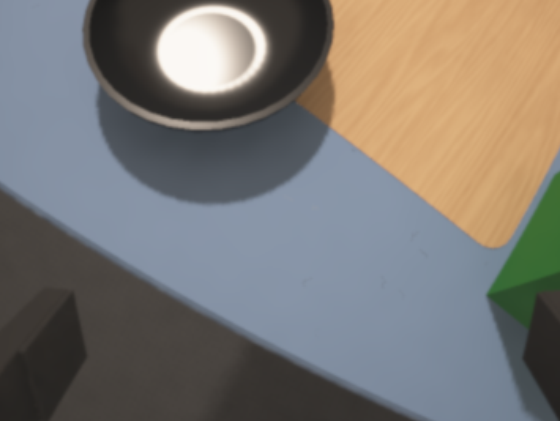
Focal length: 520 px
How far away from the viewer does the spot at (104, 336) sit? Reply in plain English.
Maybe 43 in.
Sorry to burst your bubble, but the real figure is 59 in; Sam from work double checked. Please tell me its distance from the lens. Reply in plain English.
The depth is 59 in.
